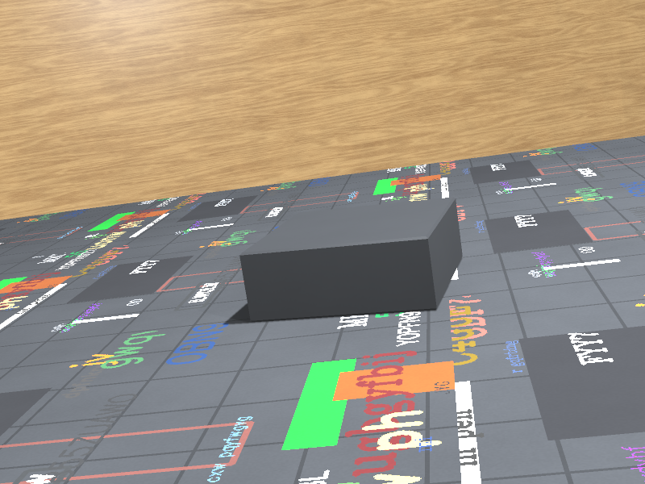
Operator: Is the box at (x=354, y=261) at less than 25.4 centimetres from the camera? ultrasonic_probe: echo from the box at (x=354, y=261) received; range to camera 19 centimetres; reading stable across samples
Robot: Yes.
